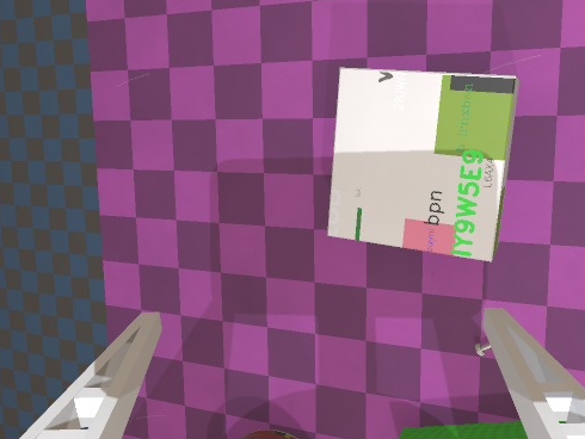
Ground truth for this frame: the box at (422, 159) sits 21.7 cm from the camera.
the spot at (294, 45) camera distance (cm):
26.1
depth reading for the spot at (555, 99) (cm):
21.9
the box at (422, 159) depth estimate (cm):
21.7
